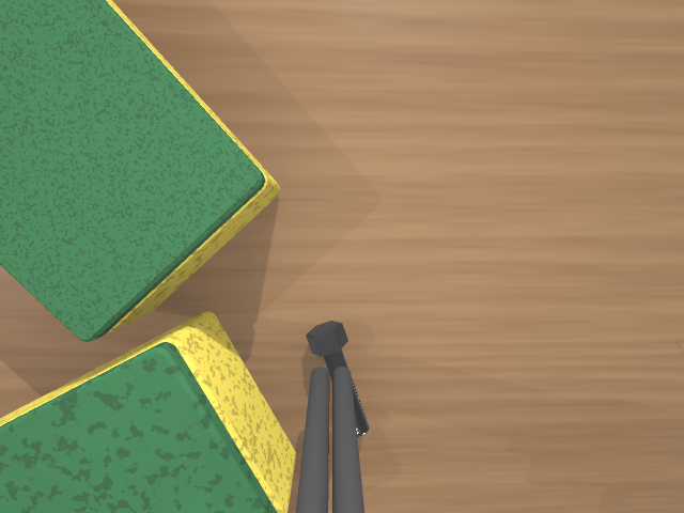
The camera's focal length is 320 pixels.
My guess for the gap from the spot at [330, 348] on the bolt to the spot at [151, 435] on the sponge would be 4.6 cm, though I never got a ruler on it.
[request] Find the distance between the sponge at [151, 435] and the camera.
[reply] Roughly 8.7 cm from the viewpoint.
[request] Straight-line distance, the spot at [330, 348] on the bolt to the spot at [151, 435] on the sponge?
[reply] Around 5.7 cm, point to point.
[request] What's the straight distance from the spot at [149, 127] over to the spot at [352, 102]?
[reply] They're about 6.7 cm apart.
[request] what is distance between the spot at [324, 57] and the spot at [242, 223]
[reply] Around 6.6 cm.
